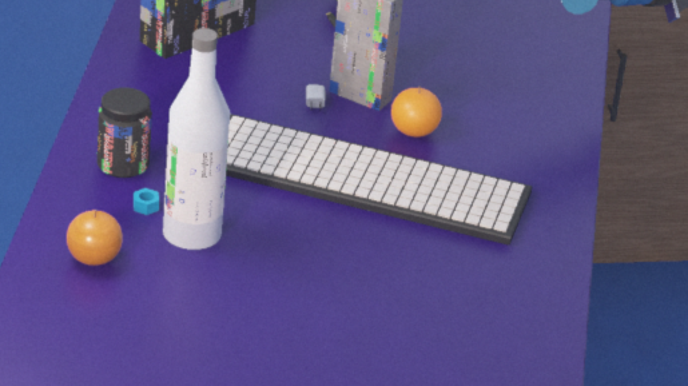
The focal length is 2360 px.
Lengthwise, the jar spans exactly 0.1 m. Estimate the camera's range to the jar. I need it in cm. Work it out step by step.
Real size = 10.0 cm, as given
Edge pixels: (122, 177), (126, 89)
Size in the image = √((126 - 122)² + (177 - 89)²) = 88 px
Distance = focal length · real size / size in the image = 2360 · 10.0 / 88 = 268.2 cm
